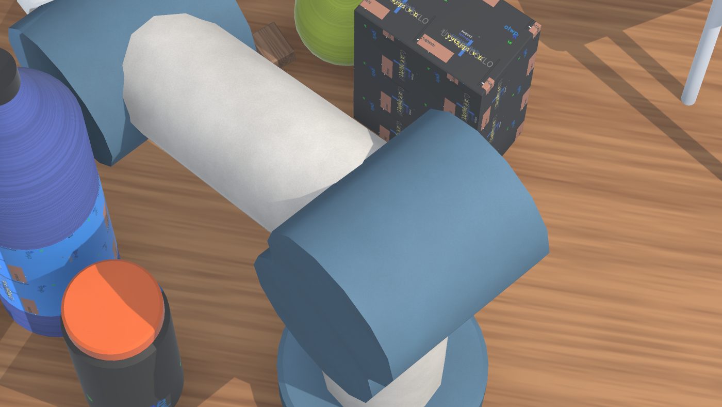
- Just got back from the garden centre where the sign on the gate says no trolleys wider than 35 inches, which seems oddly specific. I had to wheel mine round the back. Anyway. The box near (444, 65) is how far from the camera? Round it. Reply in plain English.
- The box near (444, 65) sits about 52 inches away.
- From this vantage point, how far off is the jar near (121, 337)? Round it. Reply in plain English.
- The jar near (121, 337) sits about 49 inches away.
